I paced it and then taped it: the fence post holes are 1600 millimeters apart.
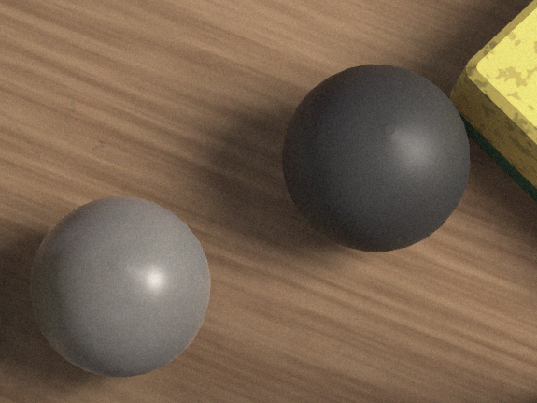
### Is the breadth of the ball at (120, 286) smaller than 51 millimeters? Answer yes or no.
Yes

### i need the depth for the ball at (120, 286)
402 millimeters

